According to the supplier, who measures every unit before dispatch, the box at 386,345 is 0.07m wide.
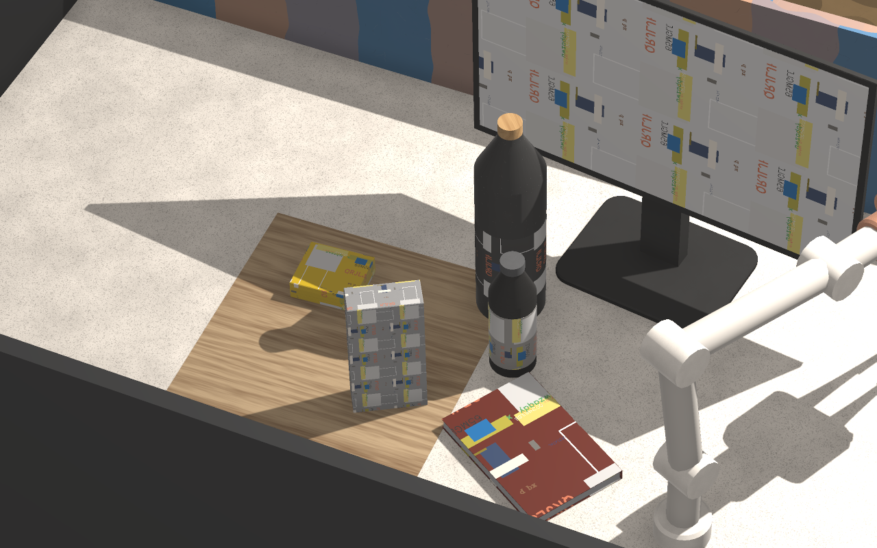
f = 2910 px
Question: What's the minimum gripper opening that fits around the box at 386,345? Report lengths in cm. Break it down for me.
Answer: Actual size: about 7.0 cm (your figure)
No estimate is needed, so the answer is 7.0 cm.
